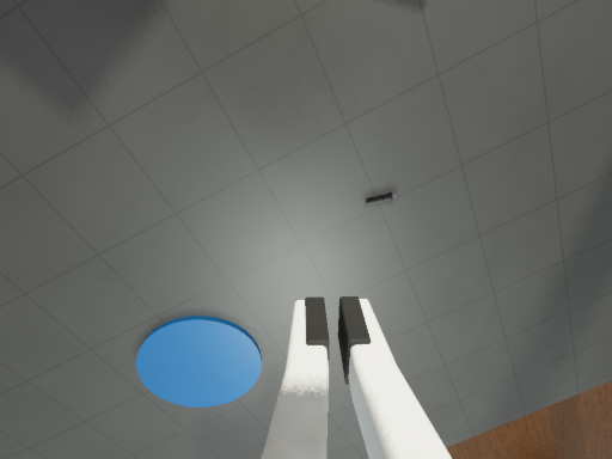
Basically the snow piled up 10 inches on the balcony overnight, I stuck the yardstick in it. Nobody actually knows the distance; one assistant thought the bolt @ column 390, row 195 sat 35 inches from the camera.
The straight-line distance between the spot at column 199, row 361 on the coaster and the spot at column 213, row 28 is 8 inches.
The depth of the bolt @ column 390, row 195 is 7 inches.
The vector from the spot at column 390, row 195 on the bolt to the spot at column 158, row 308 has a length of 6.4 inches.
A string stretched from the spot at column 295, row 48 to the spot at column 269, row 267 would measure 4.8 inches.
